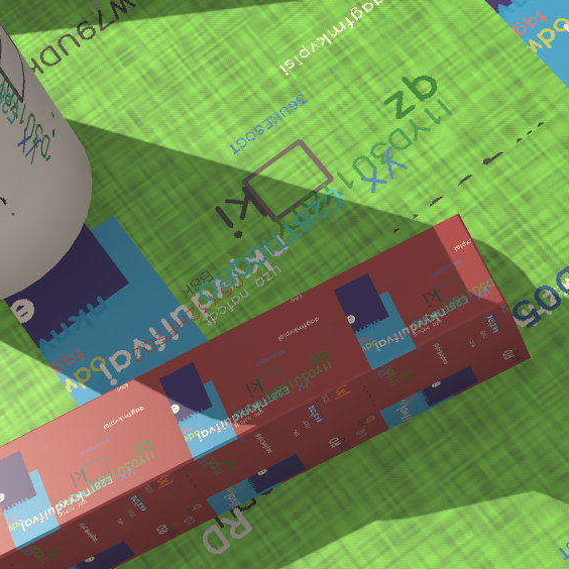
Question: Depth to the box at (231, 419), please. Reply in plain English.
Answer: 820 mm or so.

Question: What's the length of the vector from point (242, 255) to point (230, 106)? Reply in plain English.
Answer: About 66 mm.

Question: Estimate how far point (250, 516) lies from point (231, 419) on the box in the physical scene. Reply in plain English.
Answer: I'd say 46 mm.

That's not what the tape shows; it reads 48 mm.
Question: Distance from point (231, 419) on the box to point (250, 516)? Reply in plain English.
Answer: I get 48 mm.

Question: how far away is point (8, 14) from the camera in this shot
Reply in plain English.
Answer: 1023 mm.

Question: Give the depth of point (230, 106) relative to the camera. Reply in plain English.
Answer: It's 969 mm away.

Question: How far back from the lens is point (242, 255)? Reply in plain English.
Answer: The depth is 935 mm.

